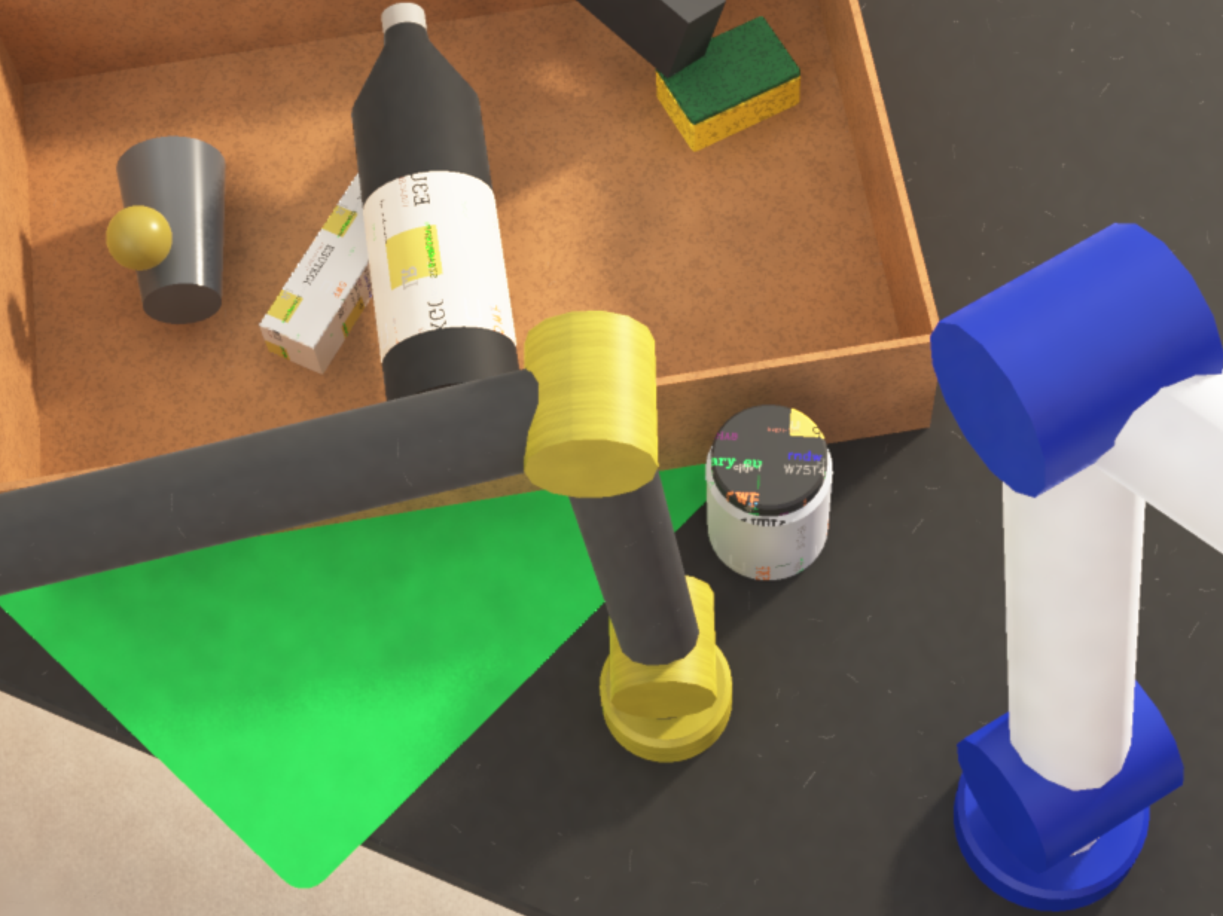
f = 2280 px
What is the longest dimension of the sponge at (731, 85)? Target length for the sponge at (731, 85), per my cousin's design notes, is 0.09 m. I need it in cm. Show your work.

Distance from the camera ~ 162.4 cm
Endpoints: (669, 113), (788, 54)
Size in the image = sqrt((788 - 669)**2 + (113 - 54)**2) = 133 px
True size = distance from the camera * size in the image / focal length = 162.4 * 133 / 2280 = 9.5 cm
